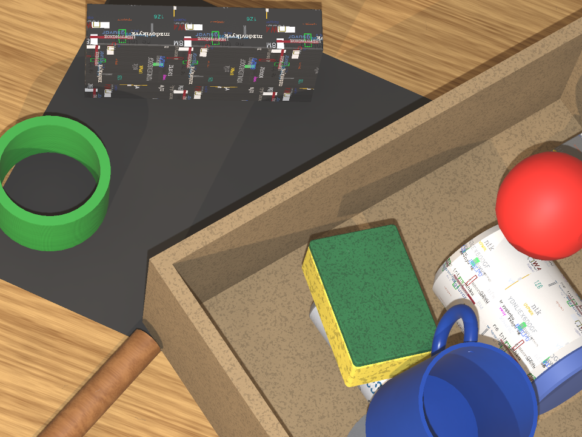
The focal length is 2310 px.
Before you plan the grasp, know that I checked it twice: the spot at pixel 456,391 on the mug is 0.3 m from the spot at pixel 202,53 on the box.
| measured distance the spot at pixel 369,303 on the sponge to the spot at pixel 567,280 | 0.2 m |
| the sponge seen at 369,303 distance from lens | 1.5 m |
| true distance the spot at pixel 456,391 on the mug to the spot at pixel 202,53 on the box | 0.3 m |
